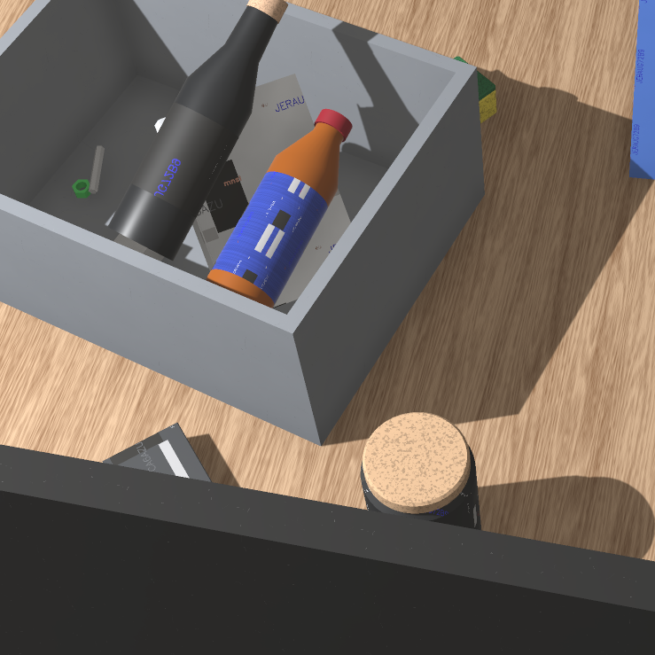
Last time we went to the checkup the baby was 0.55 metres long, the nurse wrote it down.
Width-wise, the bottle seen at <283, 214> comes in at 0.06 metres.
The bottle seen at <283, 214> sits 1.25 metres from the camera.
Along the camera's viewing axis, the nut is 1.48 metres out.
